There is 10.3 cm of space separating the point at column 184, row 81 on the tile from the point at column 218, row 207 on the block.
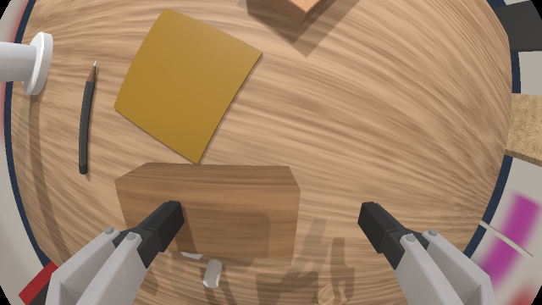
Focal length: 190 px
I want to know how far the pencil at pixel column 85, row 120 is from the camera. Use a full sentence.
The distance between the lens and the pencil at pixel column 85, row 120 is 12.9 cm.
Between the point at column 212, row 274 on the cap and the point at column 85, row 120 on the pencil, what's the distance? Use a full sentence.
Between the point at column 212, row 274 on the cap and the point at column 85, row 120 on the pencil, the distance is 21.3 cm.
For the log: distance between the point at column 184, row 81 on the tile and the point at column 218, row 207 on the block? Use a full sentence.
Between the point at column 184, row 81 on the tile and the point at column 218, row 207 on the block, the distance is 10.3 cm.
